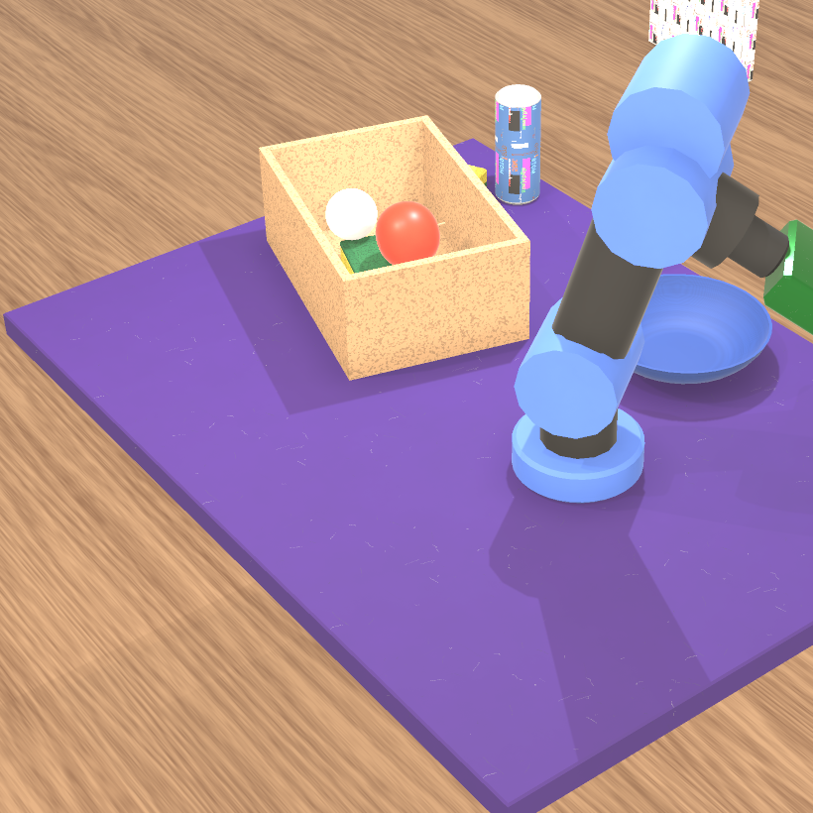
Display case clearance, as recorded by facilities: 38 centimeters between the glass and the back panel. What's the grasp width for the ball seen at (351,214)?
6 centimeters
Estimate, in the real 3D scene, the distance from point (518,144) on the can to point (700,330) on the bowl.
34 centimeters
